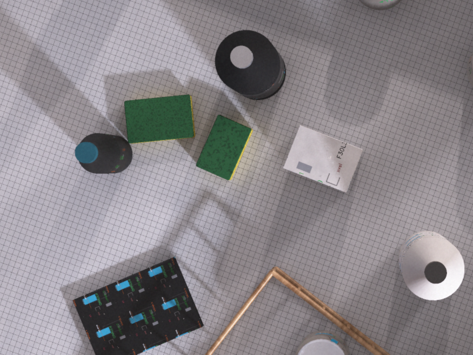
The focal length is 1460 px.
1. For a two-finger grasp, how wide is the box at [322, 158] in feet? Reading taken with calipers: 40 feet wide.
40 feet can't be right. It looks like about 0.2 feet.
